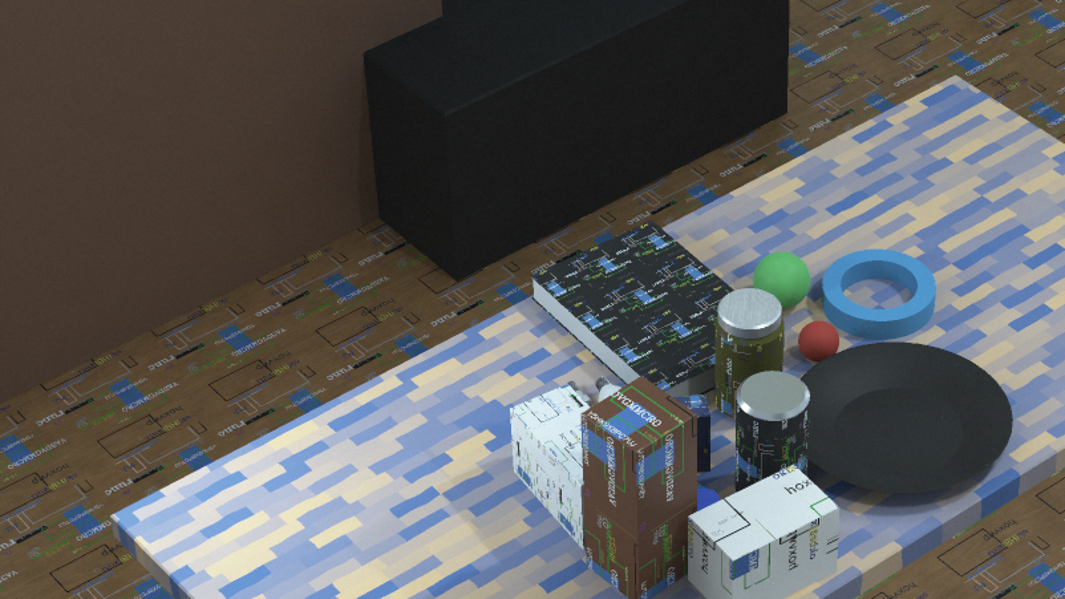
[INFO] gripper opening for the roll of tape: 0.11 m
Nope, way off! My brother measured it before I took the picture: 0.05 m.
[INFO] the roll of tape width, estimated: 0.05 m
